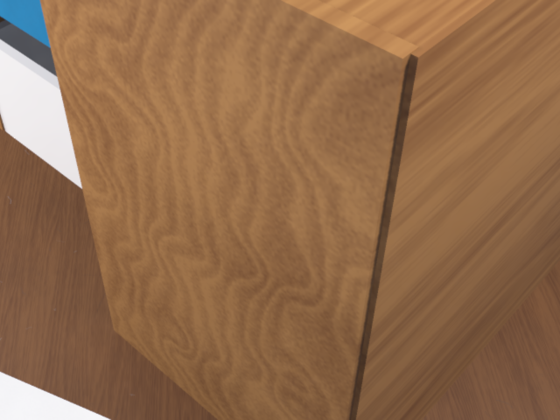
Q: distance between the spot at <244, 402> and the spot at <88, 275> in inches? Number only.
9.4
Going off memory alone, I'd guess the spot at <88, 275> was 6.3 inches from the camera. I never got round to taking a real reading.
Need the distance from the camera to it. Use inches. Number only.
29.3
